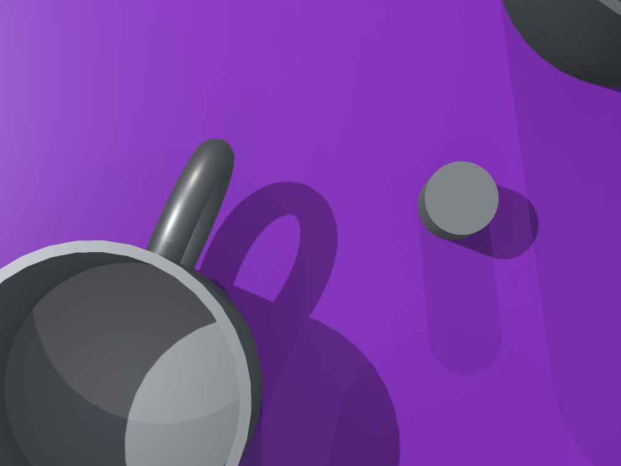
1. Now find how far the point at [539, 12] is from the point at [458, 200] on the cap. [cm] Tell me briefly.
Somewhere around 6 cm.
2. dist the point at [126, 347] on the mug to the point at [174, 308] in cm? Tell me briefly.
Around 2 cm, point to point.
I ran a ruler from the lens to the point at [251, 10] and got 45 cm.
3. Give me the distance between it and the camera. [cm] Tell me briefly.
45 cm.
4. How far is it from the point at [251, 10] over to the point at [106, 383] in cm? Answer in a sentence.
I get 12 cm.
